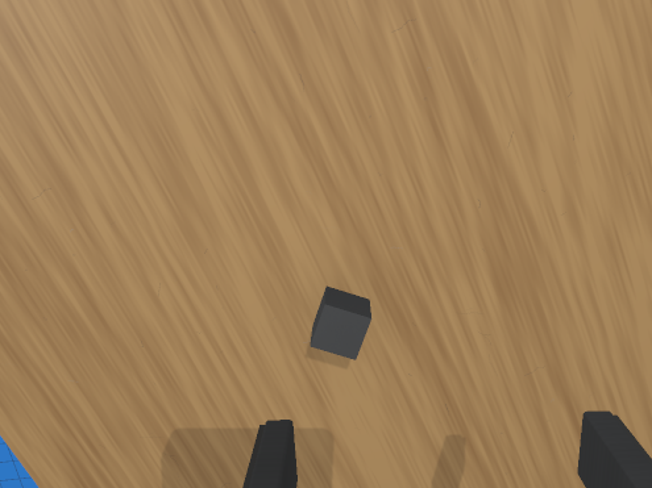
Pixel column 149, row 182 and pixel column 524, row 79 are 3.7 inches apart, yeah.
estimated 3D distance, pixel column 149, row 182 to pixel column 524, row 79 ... 3.7 inches
